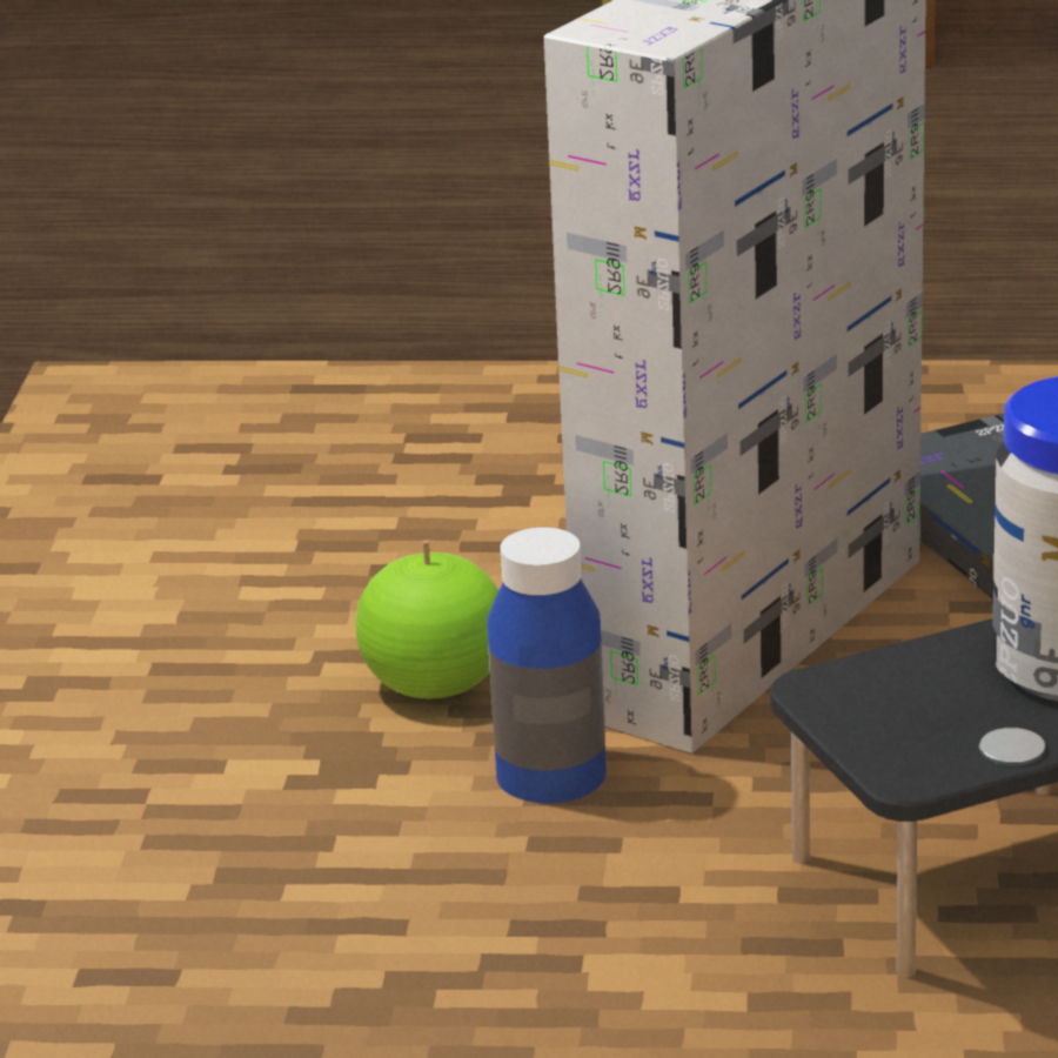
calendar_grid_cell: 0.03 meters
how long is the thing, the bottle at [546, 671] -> 0.11 meters
